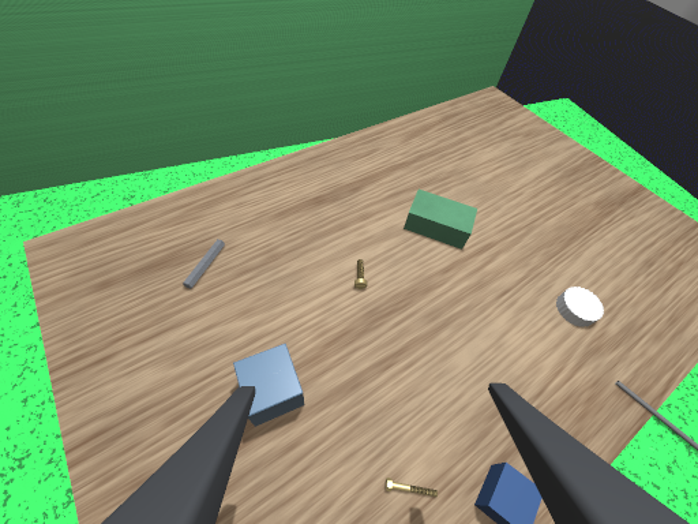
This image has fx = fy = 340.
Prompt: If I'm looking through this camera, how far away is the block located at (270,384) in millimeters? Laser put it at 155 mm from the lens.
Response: 155 mm

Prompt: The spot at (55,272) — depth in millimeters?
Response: about 206 mm

